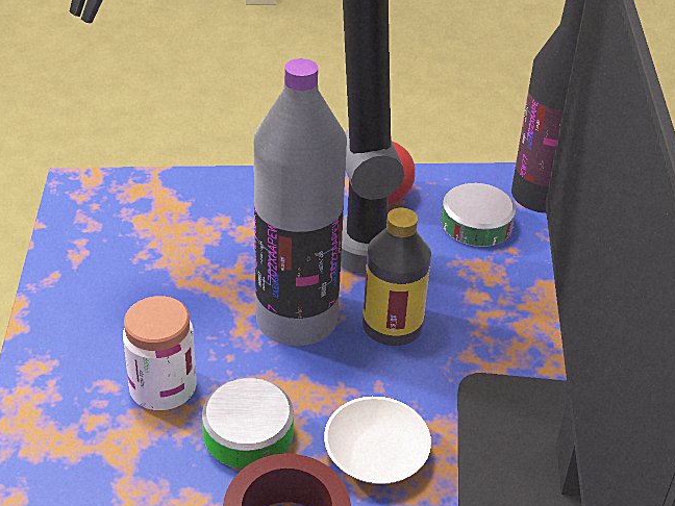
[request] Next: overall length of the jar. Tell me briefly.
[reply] Approximately 4.3 inches.
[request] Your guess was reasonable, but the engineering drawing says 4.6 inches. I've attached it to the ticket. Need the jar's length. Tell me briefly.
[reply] Based on your figure, 4.6 inches.
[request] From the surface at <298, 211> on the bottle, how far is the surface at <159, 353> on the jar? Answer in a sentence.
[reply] I get 7.7 inches.
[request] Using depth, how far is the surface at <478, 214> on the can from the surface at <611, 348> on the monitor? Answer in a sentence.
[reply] I get 19.9 inches.
